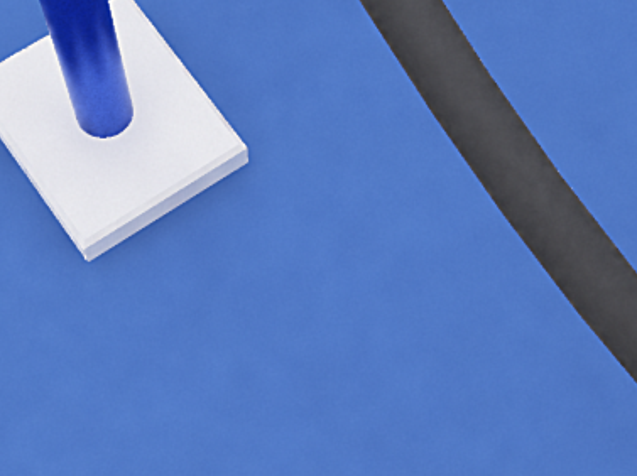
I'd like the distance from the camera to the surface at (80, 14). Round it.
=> 43 cm
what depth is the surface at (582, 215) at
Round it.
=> 21 cm
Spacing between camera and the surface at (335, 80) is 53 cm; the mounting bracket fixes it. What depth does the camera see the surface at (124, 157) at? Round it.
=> 50 cm
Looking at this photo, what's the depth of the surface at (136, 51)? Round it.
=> 52 cm
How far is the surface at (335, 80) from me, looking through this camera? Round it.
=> 53 cm
